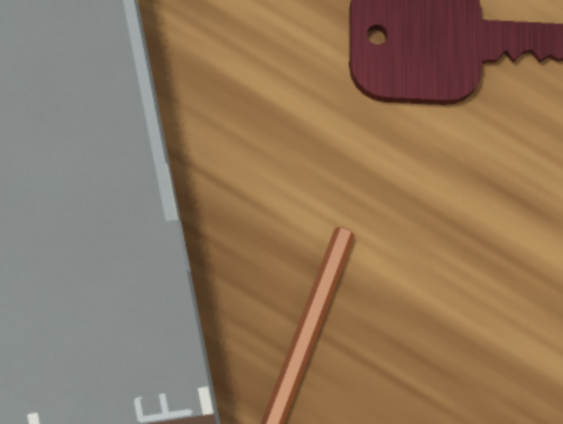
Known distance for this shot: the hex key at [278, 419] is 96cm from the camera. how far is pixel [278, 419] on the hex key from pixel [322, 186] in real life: About 5.8cm
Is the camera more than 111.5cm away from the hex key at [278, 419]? No
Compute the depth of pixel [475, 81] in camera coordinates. About 99.2cm
